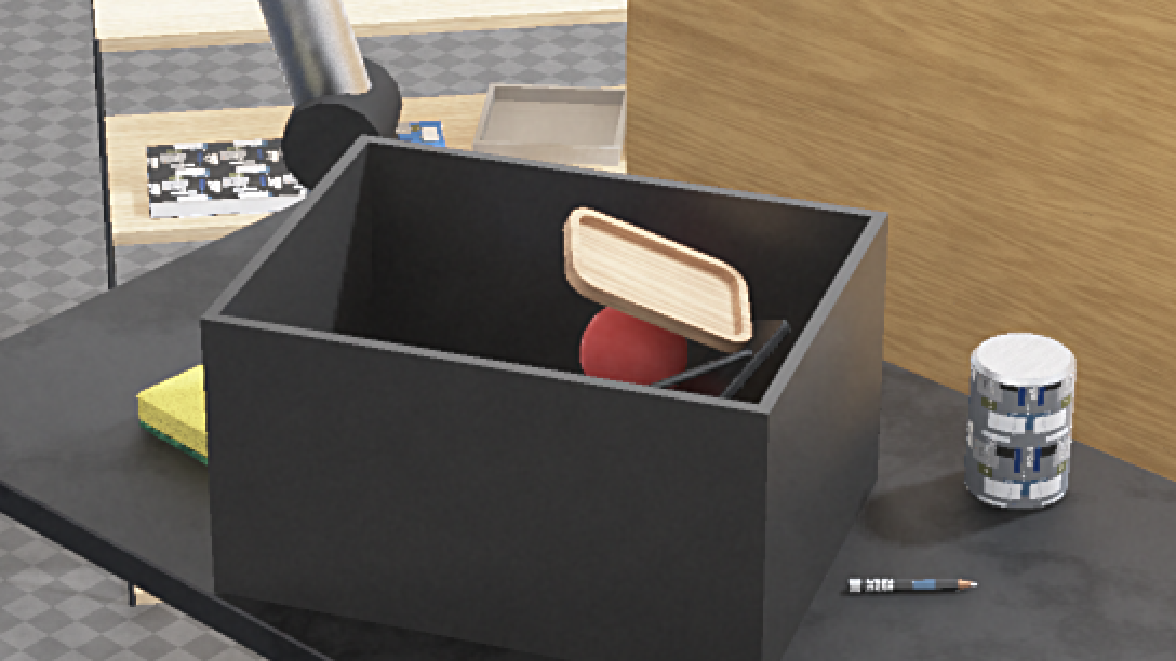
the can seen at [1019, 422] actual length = 0.13 m
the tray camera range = 2.75 m
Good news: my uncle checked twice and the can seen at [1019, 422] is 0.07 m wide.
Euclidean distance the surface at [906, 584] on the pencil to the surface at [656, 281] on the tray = 0.27 m
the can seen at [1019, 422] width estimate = 0.07 m
